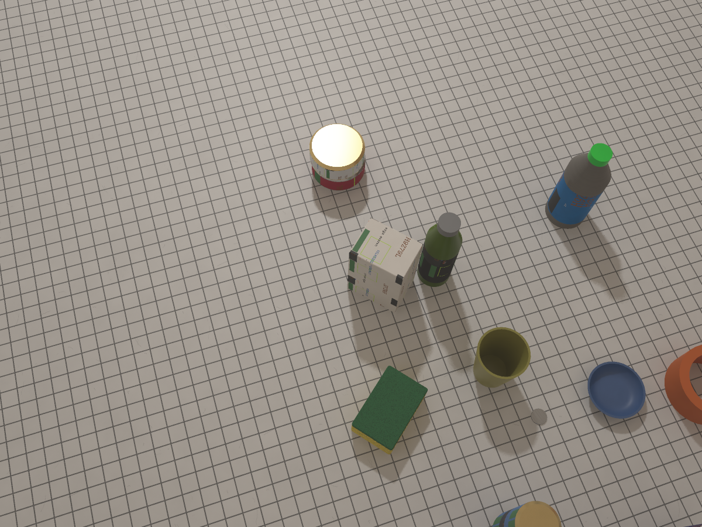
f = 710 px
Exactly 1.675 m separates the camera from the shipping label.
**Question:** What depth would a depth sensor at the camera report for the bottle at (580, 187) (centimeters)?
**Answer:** 100.8

